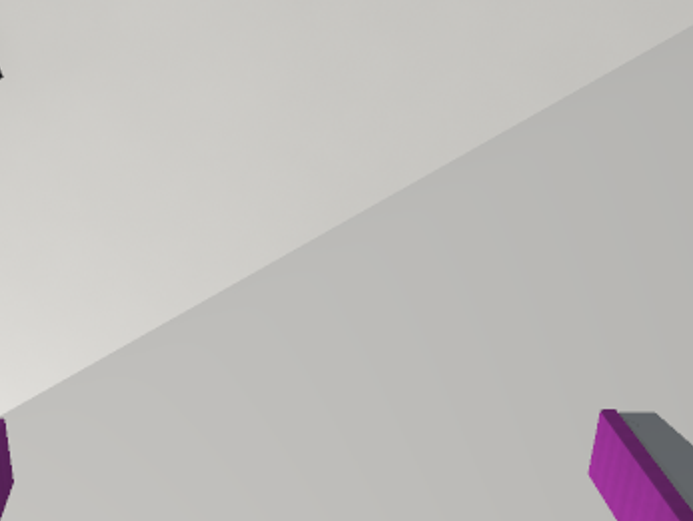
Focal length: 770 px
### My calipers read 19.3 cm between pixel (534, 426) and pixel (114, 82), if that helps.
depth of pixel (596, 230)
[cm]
Approx. 26.7 cm

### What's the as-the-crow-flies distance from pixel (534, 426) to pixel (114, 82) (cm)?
19.3 cm

